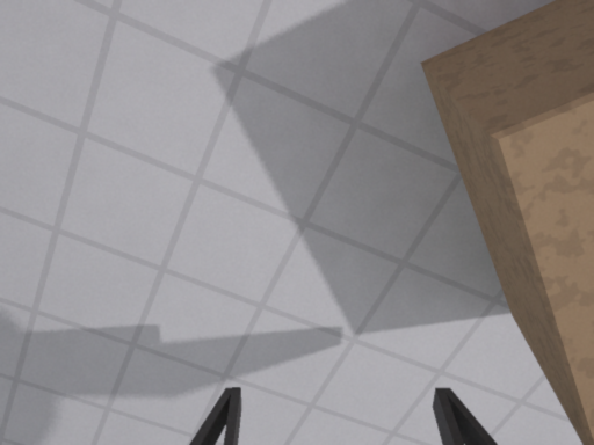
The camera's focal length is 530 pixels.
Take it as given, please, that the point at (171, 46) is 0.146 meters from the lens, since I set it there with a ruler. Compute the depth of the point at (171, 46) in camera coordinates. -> 0.146 meters
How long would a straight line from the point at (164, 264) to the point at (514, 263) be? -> 0.11 meters
